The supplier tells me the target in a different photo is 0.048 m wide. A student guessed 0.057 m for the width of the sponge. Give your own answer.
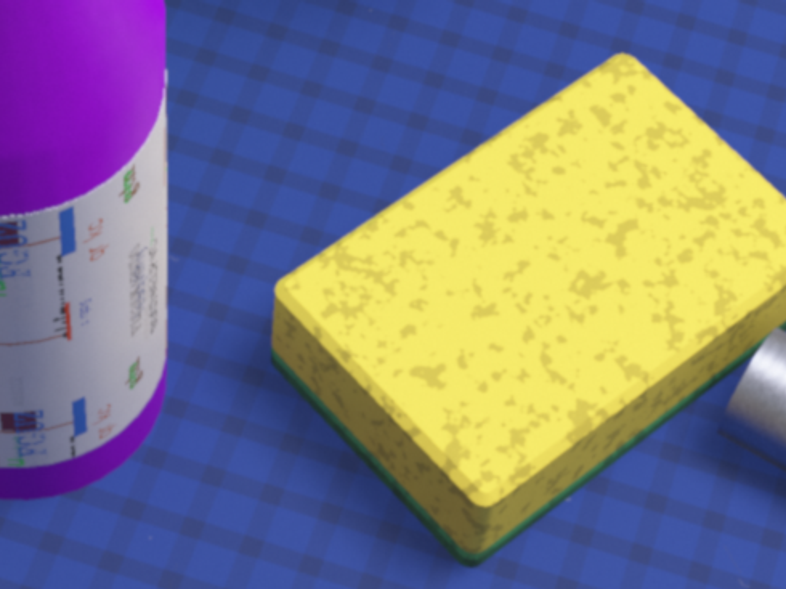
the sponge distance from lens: 0.529 m
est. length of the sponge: 0.108 m
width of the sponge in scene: 0.073 m
